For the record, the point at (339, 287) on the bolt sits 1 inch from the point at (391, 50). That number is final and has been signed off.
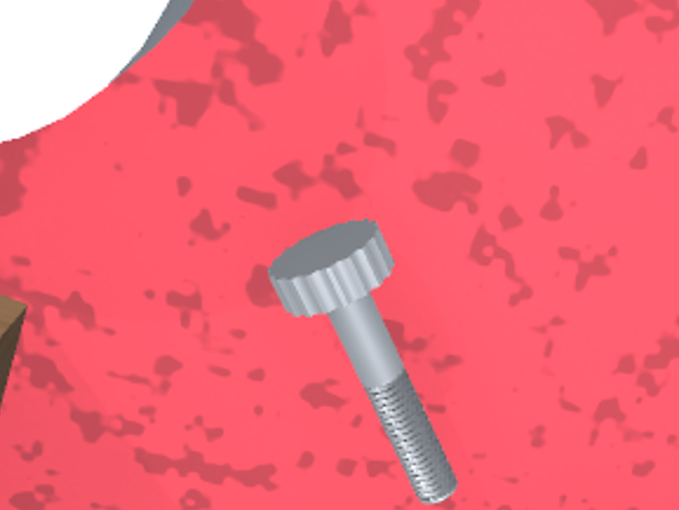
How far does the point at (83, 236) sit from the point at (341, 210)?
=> approx. 1.2 inches
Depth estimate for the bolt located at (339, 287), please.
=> approx. 4.2 inches
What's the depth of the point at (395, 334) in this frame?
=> approx. 4.8 inches
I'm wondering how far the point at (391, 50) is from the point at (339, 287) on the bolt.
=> 1 inch
